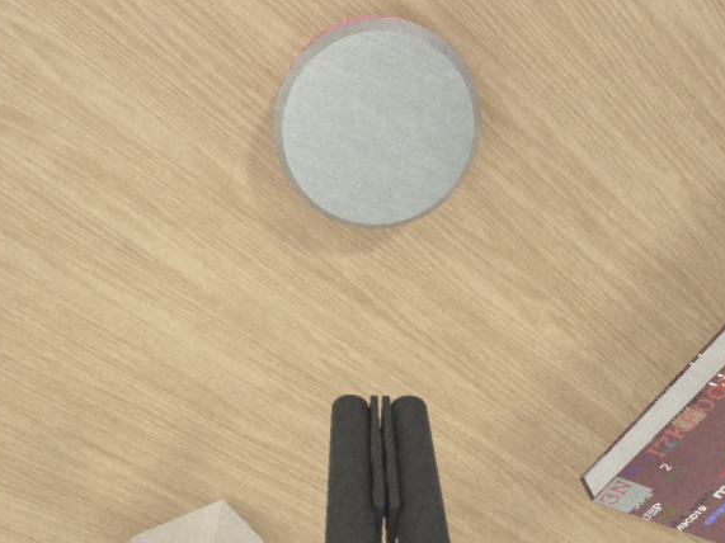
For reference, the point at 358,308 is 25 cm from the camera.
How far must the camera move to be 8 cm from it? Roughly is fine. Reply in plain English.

That comes to 17 cm.

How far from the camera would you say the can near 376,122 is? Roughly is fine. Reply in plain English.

Seen from the camera, the can near 376,122 lies at a depth of 18 cm.

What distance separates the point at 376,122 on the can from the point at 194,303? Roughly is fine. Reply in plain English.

From the point at 376,122 on the can to the point at 194,303 it is 12 cm.

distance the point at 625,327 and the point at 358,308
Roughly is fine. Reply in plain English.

The point at 625,327 and the point at 358,308 are 13 cm apart.

